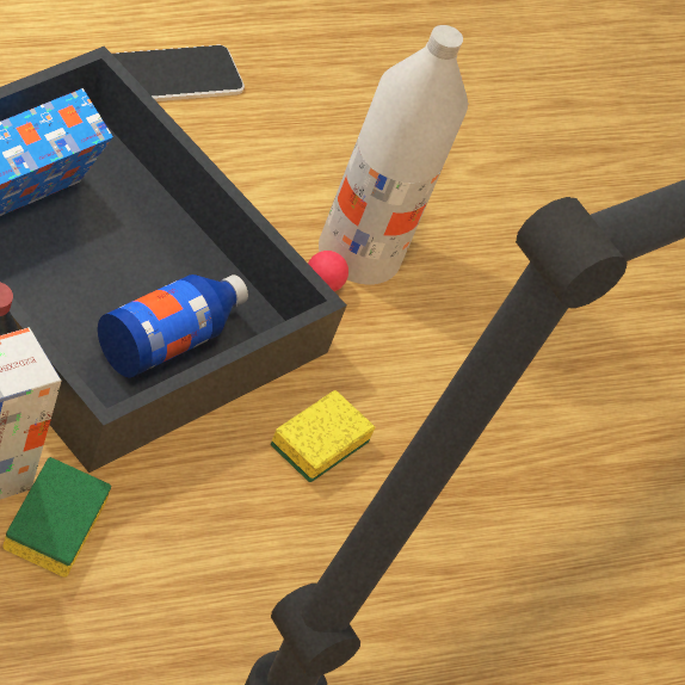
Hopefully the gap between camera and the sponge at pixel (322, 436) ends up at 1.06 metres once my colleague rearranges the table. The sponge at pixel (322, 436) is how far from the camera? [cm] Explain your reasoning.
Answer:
Physical size ≈ 6.1 cm
Edges: (304, 409), (340, 461)
Size in pixels = √((340 - 304)² + (461 - 409)²) = 63 px
Focal length ≈ 2300 px
Distance = focal length × physical size / size in pixels = 2300 × 6.1 / 63 = 222.7 cm
